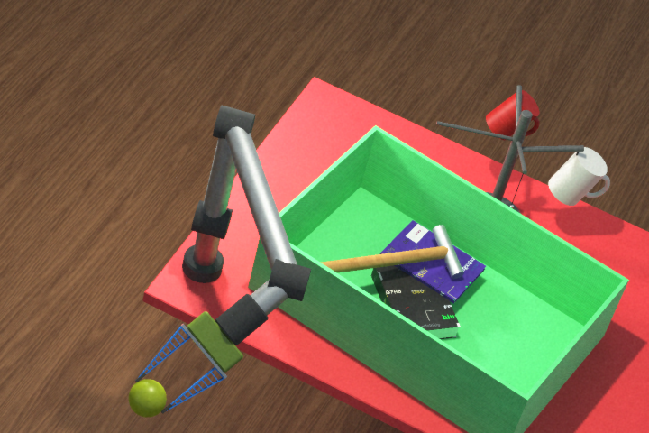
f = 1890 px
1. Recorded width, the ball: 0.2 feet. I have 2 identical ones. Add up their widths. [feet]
It works out to 0.4 feet.
